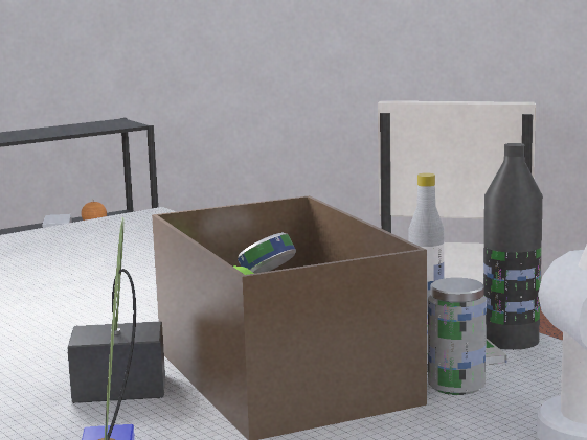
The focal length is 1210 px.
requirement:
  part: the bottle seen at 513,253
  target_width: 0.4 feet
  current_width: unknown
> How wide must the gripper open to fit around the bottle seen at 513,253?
About 0.3 feet.
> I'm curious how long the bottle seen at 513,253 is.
About 1 foot.
